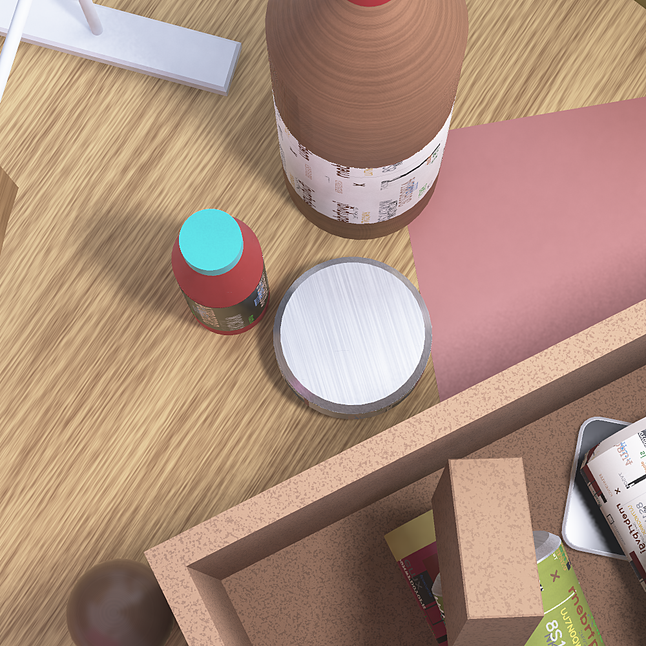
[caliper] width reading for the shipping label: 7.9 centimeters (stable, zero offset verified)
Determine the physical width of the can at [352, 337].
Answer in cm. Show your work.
Depth ≈ 94.4 cm
Endpoints: (273, 337), (431, 337)
Apparent size = 431 − 273 = 158 px
Focal length ≈ 1770 px
Physical size = depth × apparent size / focal length = 94.4 × 158 / 1770 = 8.4 cm
